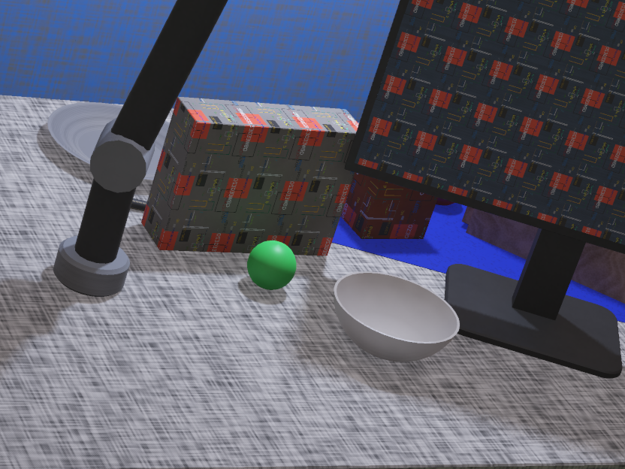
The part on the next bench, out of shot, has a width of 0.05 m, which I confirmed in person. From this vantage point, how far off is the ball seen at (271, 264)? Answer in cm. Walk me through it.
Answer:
Physical size ≈ 5.6 cm
Opposite edges: (247, 265), (296, 265)
Apparent size = 296 − 247 = 49 px
Focal length ≈ 2110 px
Distance = focal length × physical size ÷ apparent size = 2110 × 5.6 ÷ 49 = 241.1 cm
